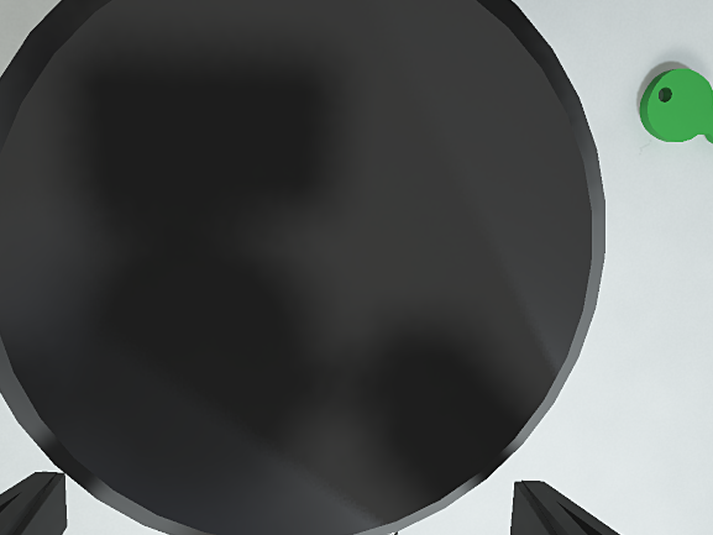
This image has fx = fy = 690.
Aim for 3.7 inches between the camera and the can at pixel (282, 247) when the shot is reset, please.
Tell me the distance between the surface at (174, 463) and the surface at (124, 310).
0.7 inches

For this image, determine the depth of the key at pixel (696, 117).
7.8 inches

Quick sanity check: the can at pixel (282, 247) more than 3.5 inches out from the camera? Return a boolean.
False

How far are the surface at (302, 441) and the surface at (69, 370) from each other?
1.1 inches

